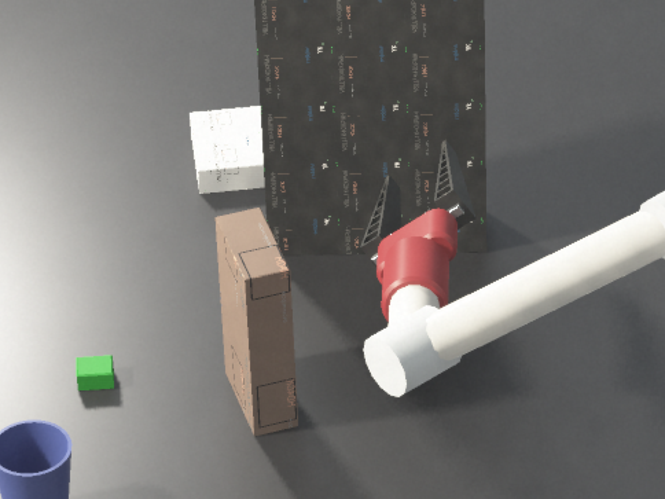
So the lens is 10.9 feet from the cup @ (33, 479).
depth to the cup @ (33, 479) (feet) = 10.9
